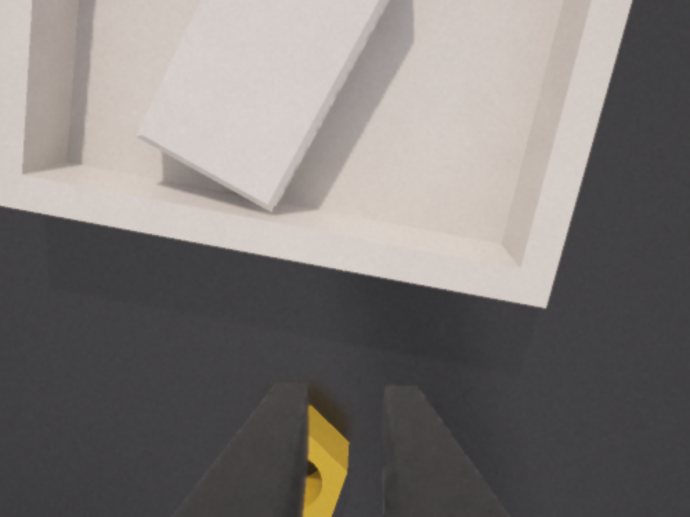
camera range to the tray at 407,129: 5.8 inches
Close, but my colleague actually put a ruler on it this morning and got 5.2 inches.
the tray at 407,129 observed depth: 5.2 inches
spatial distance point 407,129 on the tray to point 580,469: 3.6 inches
